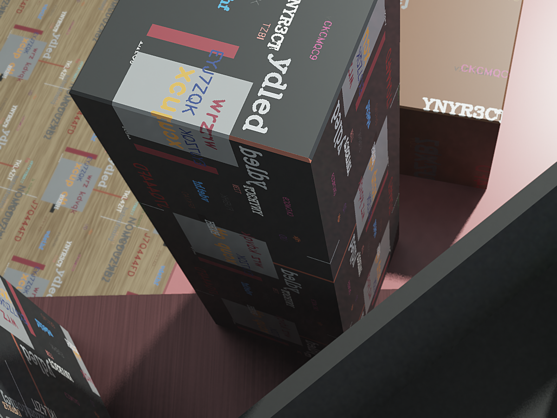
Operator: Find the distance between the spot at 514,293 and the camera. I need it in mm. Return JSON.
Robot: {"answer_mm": 397}
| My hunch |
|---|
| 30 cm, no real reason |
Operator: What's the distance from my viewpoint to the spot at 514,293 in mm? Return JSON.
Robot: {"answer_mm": 397}
